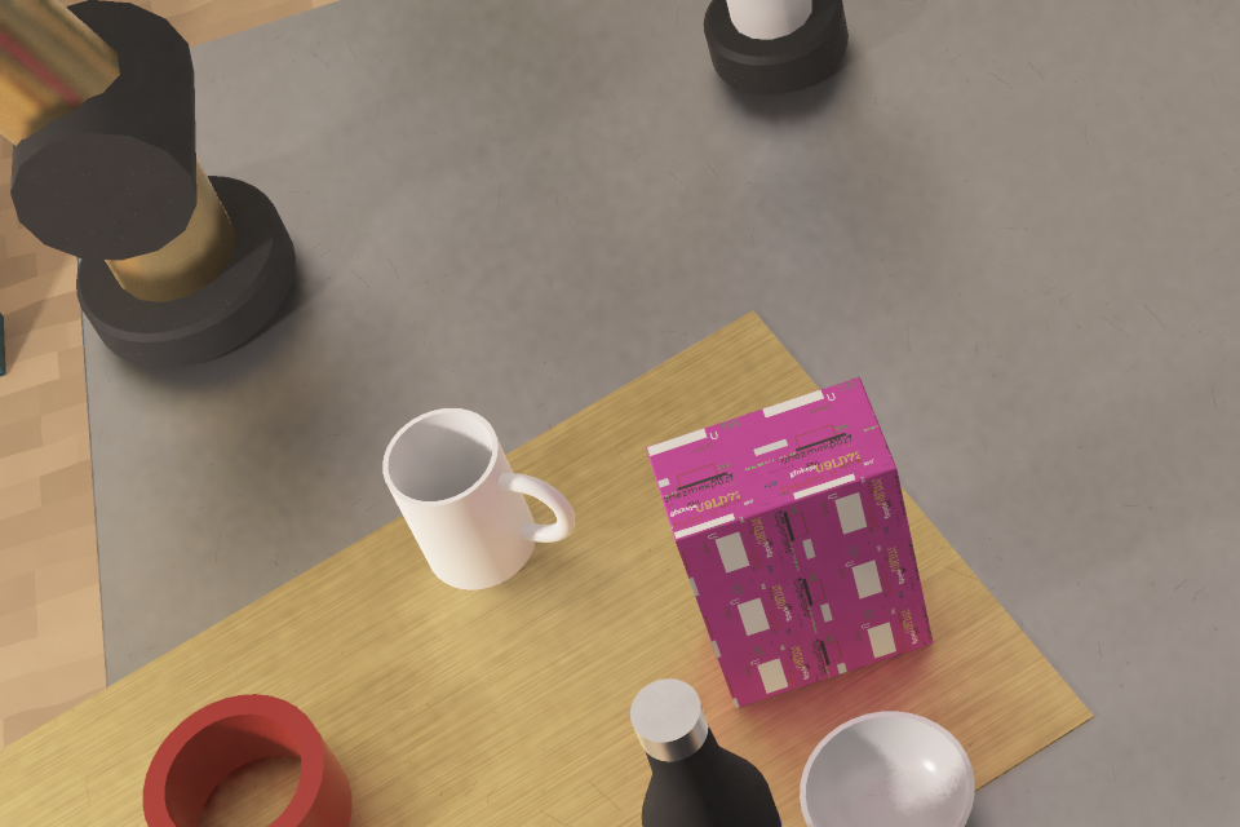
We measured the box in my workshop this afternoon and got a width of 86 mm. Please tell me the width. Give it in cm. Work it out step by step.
Actual size ≈ 8.6 cm (from the question)
Answer: 8.6 cm
